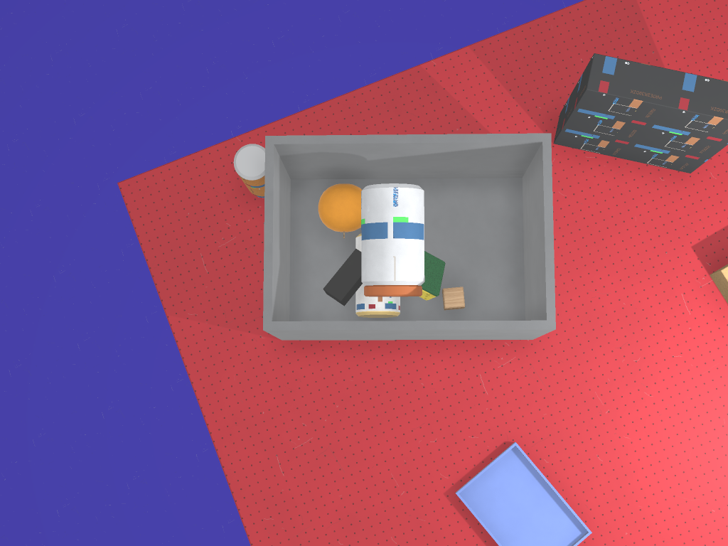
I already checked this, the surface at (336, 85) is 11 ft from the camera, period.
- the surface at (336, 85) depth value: 11 ft
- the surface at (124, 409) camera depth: 10.6 ft
